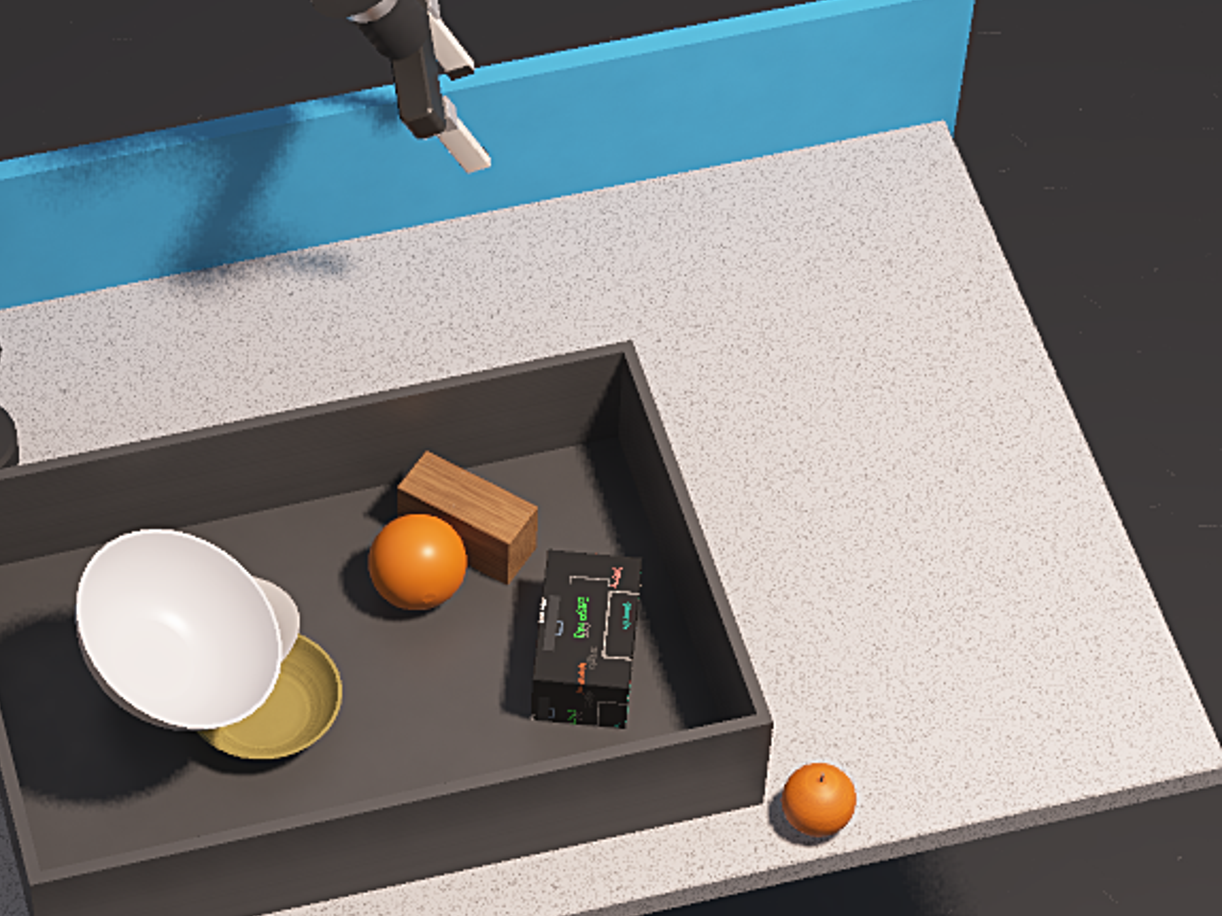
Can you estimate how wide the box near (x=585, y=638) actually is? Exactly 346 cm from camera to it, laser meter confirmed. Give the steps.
Depth = 346.0 cm, as given
Opposite edges: (539, 634), (634, 644)
Size in the image = sqrt((634 - 539)**2 + (644 - 634)**2) = 96 px
Focal length ~ 4240 px
Actual size = depth * size in the image / focal length = 346.0 * 96 / 4240 = 7.8 cm
